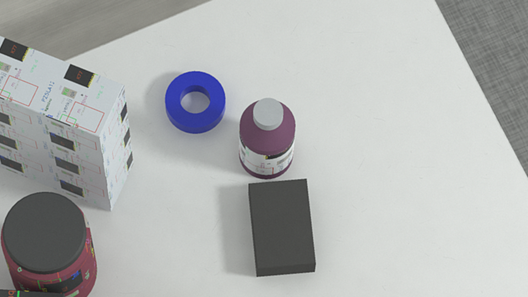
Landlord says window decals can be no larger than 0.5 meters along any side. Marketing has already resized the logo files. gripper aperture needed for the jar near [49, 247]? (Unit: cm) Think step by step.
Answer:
Distance: about 210.8 cm
Endpoints: (5, 259), (92, 243)
Span in pixels = sqrt((92 - 5)^2 + (259 - 243)^2) = 88 px
Focal length: about 2150 px
Actual span = distance * span in pixels / focal length = 210.8 * 88 / 2150 = 8.6 cm
